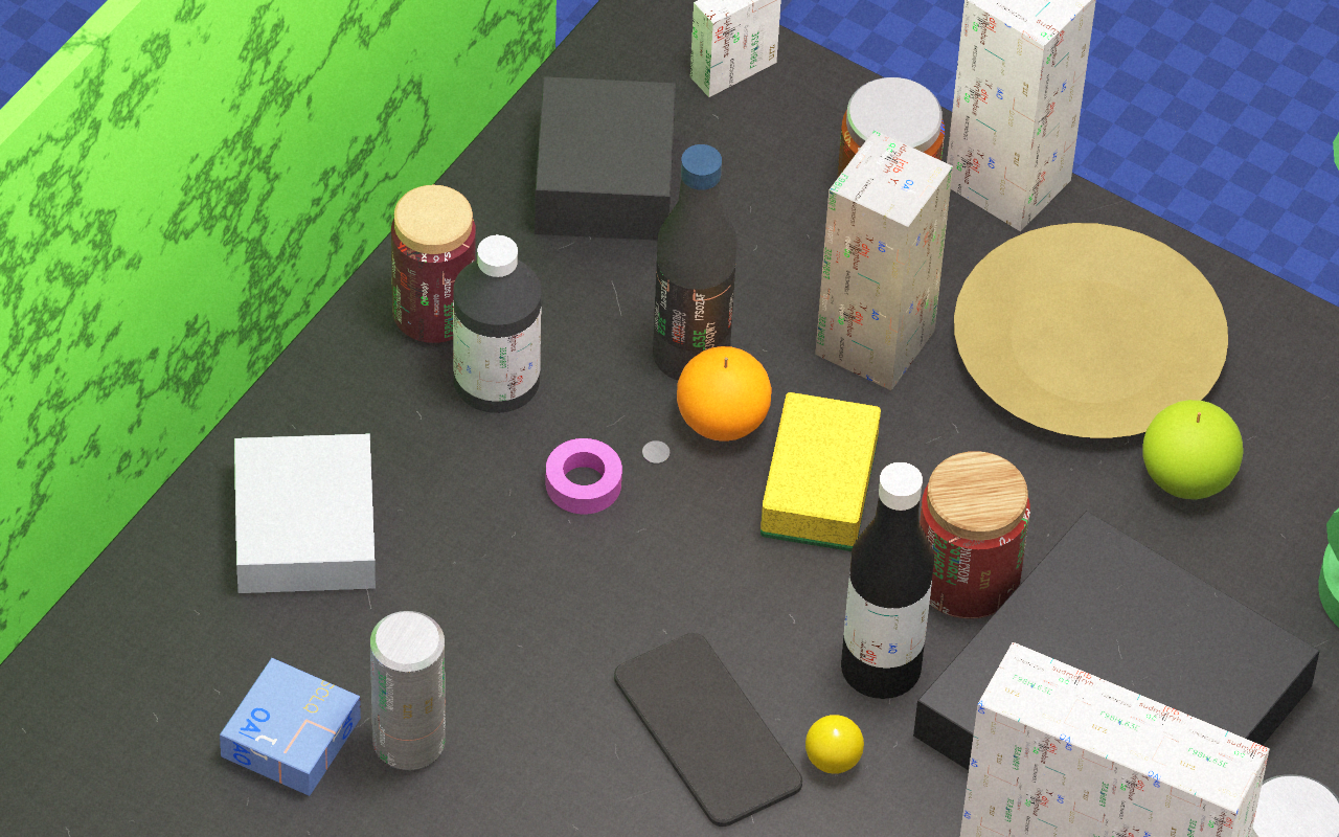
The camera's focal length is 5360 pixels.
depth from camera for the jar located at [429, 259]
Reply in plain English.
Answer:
I'd estimate 407 centimetres.
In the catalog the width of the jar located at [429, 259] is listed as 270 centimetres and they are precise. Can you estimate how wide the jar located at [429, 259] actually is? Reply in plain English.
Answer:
270 centimetres can't be right. It looks like about 6 centimetres.
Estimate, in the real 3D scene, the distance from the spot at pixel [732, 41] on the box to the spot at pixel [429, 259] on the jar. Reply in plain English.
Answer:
approx 36 centimetres
